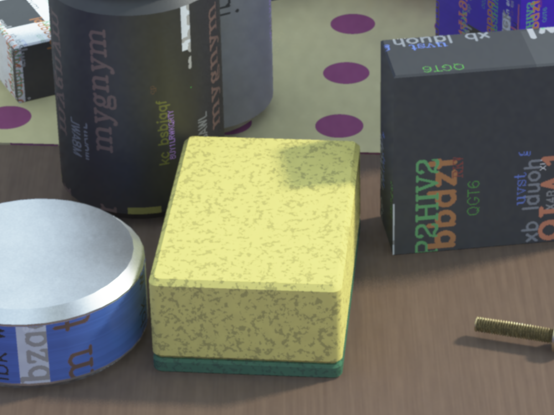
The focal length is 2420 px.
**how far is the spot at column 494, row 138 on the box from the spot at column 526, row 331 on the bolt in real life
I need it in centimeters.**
around 8 cm

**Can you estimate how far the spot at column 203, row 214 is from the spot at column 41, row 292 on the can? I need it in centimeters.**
around 7 cm

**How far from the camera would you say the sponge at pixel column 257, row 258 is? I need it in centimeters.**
around 89 cm

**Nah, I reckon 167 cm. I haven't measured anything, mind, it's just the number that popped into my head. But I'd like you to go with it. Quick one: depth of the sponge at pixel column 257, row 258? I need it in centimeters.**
around 89 cm

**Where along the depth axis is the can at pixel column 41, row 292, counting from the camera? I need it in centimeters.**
around 88 cm

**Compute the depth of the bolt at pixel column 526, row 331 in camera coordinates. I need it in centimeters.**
around 90 cm

